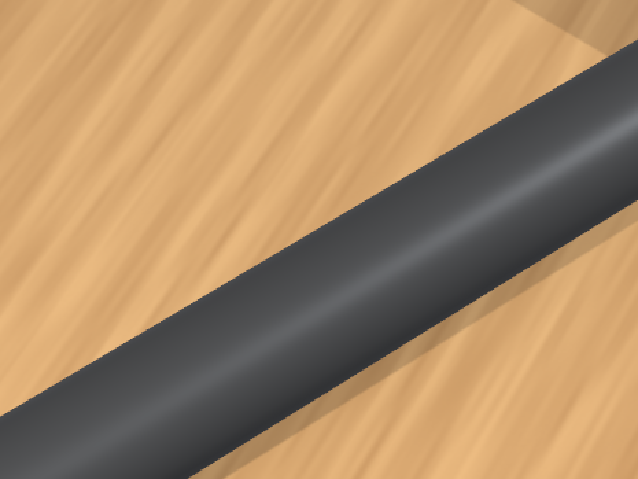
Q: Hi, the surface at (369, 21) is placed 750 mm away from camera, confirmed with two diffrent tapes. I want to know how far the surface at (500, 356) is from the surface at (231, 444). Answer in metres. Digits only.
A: 0.05
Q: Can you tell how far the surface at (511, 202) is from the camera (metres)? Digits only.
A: 0.682
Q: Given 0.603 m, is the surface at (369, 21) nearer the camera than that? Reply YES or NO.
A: NO
